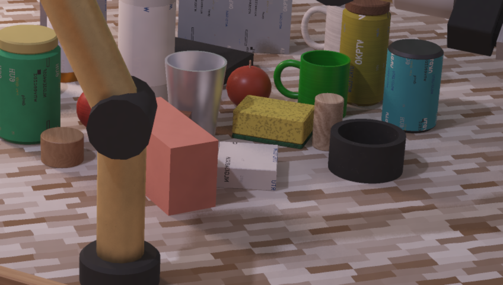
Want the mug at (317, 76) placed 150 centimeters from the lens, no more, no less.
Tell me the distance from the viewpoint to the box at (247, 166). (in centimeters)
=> 175 centimeters
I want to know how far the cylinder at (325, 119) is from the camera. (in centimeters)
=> 186 centimeters
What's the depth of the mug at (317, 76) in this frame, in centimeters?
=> 195 centimeters
